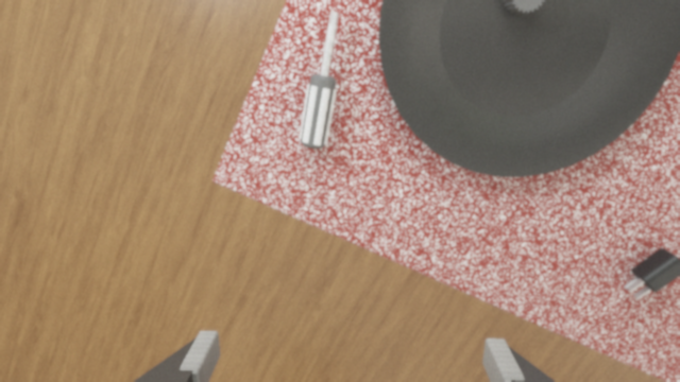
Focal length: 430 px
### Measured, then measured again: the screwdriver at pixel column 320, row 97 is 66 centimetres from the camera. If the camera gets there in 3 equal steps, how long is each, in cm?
22 centimetres.

